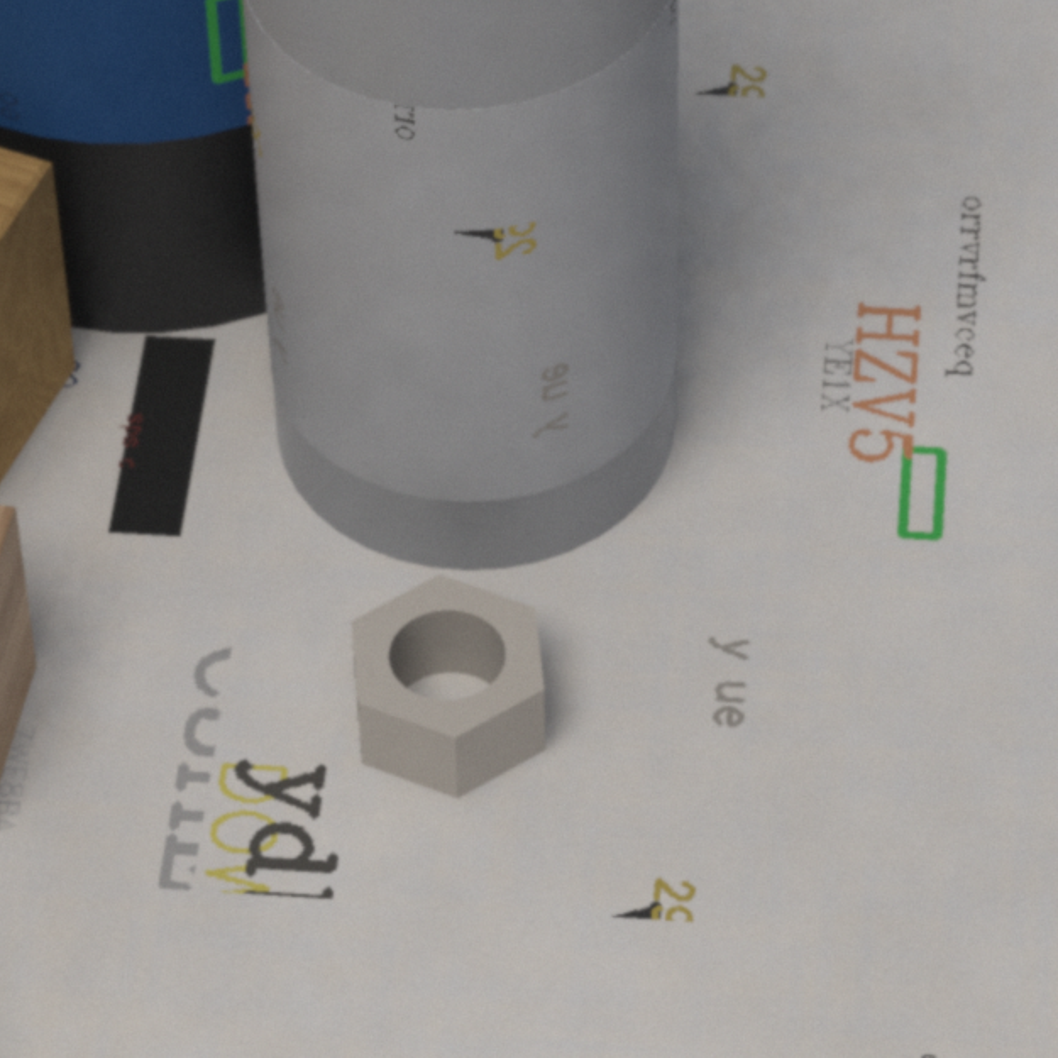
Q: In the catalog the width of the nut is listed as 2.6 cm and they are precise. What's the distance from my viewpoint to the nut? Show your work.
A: True span = 2.6 cm (from the question)
Endpoints: (356, 693), (542, 679)
Span in the image = √((542 − 356)² + (693 − 679)²) = 187 px
Focal length ≈ 5410 px
Depth = focal length × true span / span in the image = 5410 × 2.6 / 187 = 75.2 cm
